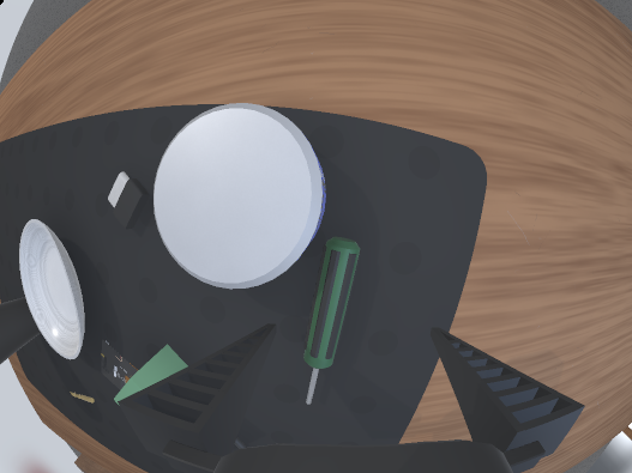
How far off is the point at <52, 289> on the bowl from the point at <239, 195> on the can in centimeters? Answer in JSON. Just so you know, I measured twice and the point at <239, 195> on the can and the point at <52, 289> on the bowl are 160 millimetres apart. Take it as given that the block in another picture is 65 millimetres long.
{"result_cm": 16}
